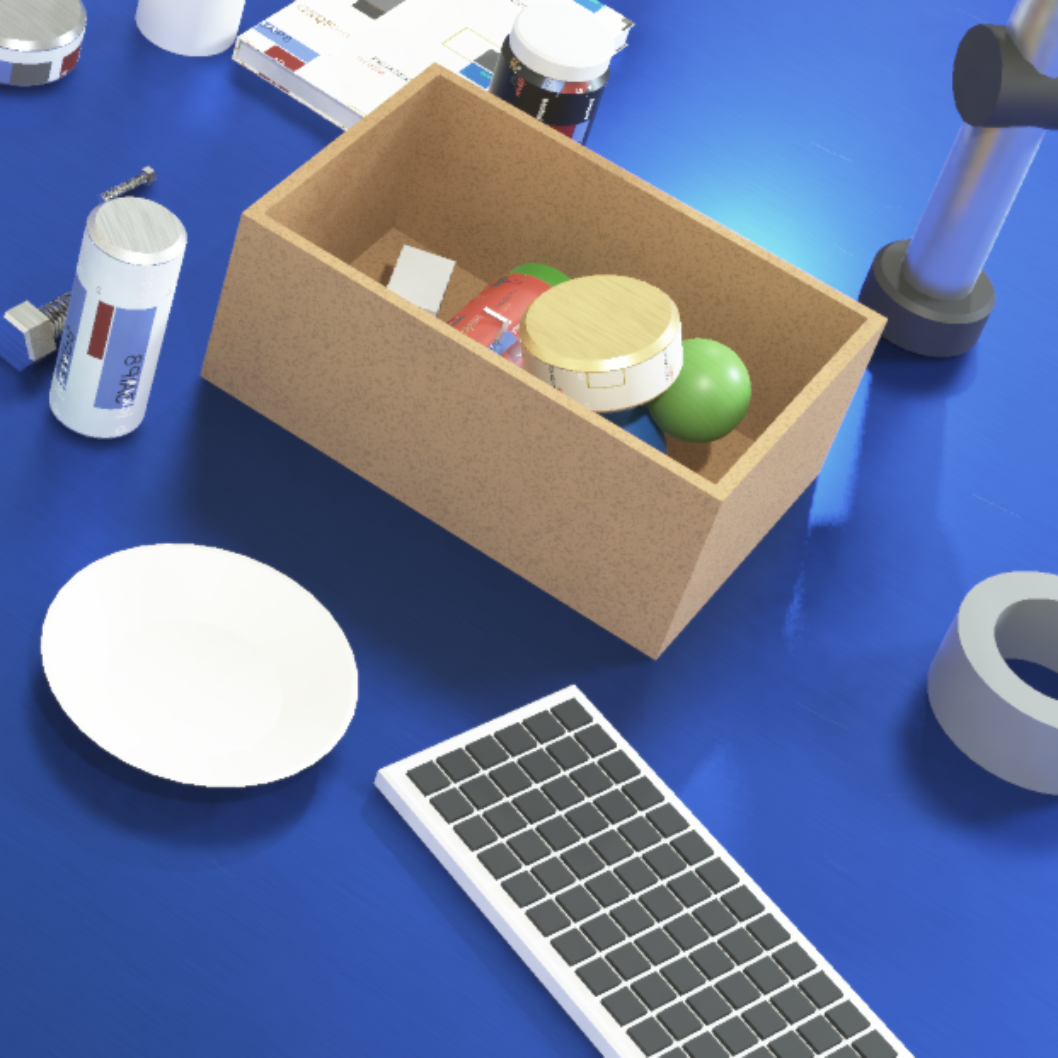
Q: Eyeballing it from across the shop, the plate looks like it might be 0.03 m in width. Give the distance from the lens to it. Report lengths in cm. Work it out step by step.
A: Actual size ≈ 16.0 cm
Edges: (44, 621), (352, 709)
Size in pixels = √((352 − 44)² + (709 − 621)²) = 320 px
Focal length ≈ 3180 px
Distance = focal length × actual size ÷ size in pixels = 3180 × 16.0 ÷ 320 = 159.0 cm
